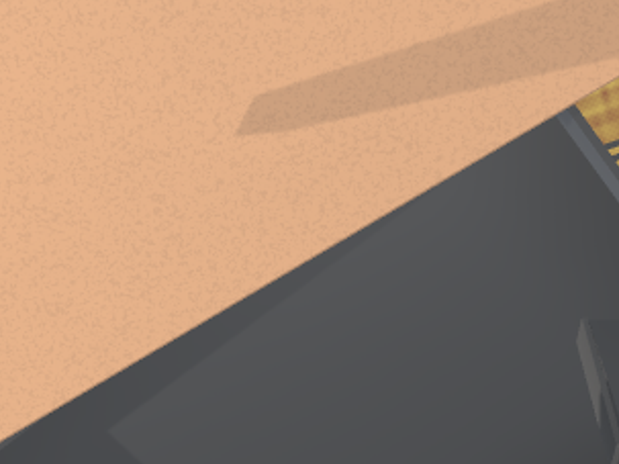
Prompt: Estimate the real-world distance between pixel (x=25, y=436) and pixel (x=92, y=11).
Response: 0.18 metres

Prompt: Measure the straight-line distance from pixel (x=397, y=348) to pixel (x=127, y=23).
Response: 0.168 metres

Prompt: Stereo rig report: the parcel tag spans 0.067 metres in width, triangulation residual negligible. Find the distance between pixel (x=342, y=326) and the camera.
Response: 0.312 metres

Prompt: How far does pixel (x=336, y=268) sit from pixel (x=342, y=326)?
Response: 0.019 metres

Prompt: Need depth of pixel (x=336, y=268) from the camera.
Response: 0.304 metres

